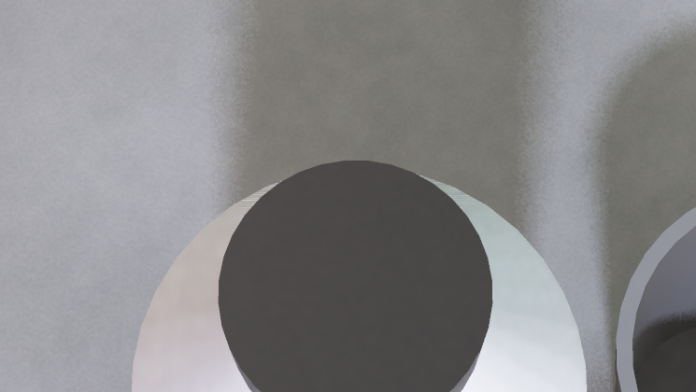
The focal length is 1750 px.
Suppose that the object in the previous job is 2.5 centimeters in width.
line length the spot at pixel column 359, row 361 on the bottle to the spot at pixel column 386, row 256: 1.2 centimeters
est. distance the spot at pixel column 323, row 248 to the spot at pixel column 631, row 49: 23.9 centimeters
